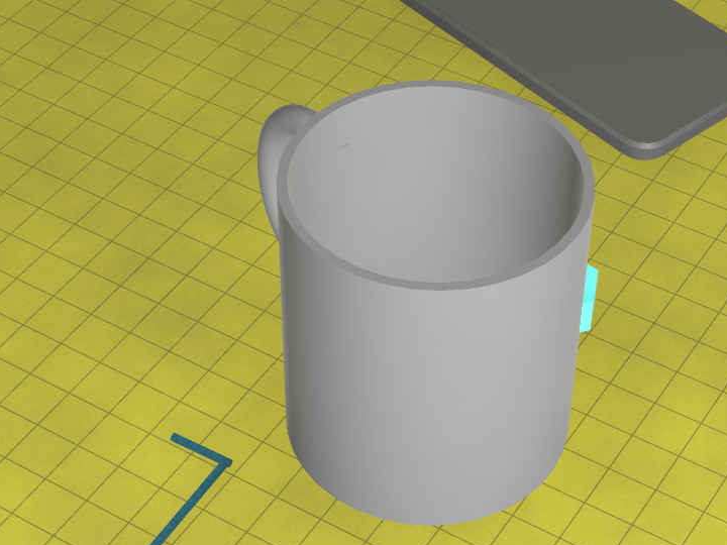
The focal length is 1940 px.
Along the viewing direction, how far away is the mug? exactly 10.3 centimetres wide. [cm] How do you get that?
True size ≈ 10.3 cm, as given
Endpoints: (282, 319), (584, 285)
Size in pixels = √((584 - 282)² + (319 - 285)²) = 304 px
Distance = focal length × true size / size in pixels = 1940 × 10.3 / 304 = 65.7 cm
